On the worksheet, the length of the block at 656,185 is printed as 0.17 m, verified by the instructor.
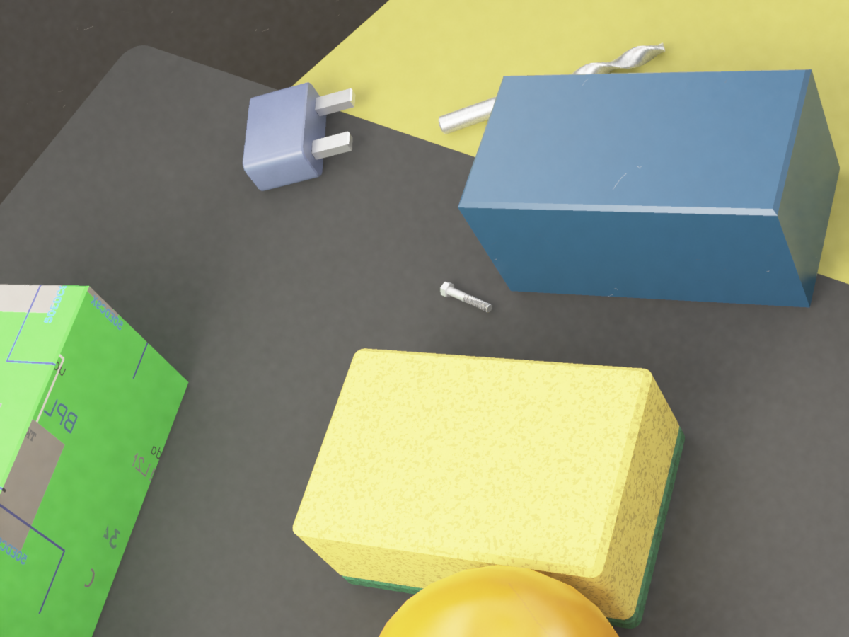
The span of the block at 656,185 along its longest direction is 0.17 m.
